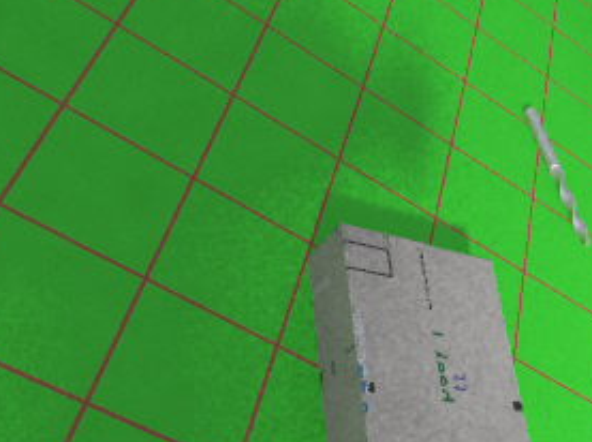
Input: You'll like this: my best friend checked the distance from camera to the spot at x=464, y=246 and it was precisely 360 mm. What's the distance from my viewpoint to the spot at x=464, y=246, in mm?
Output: 360
